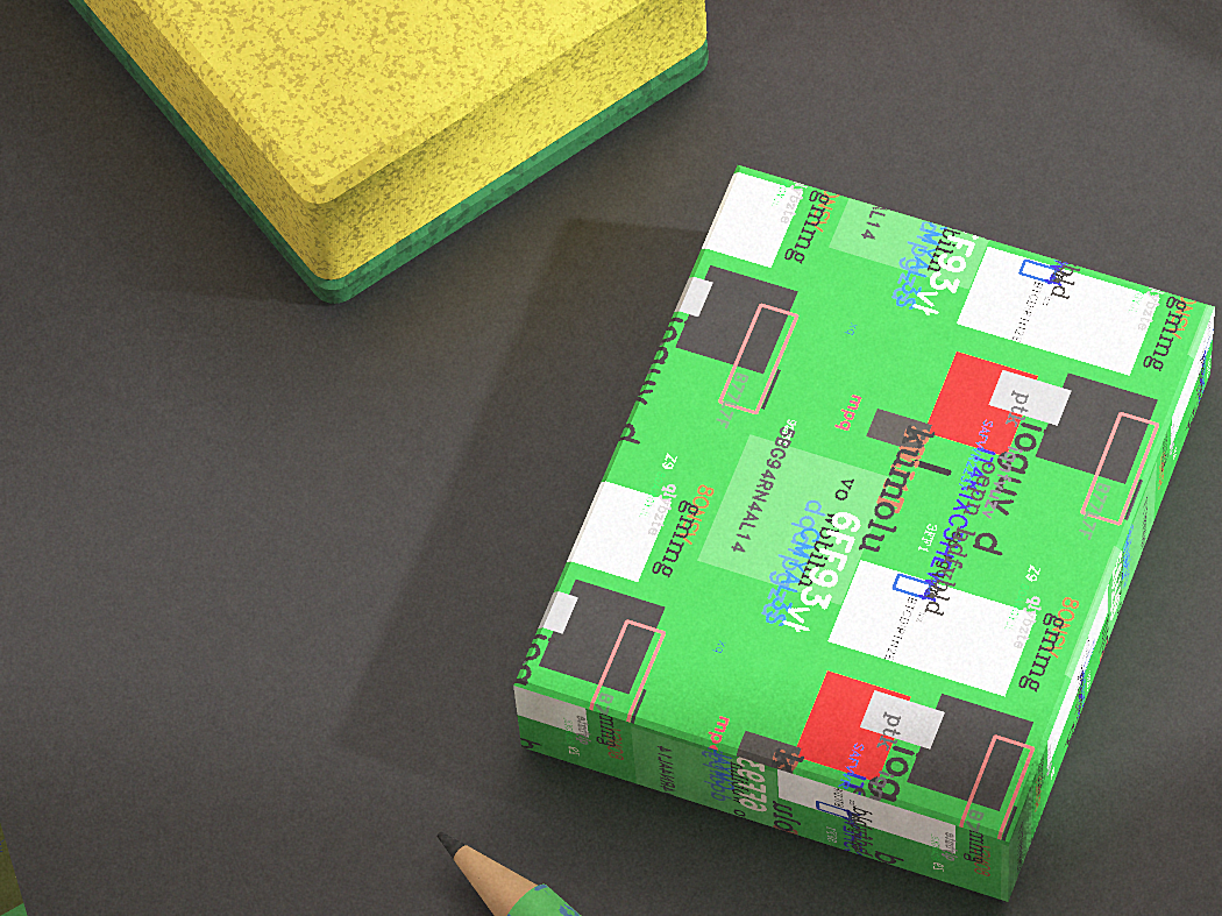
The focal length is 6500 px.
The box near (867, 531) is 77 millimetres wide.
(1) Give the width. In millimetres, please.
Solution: 77 millimetres
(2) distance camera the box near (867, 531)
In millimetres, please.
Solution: 943 millimetres
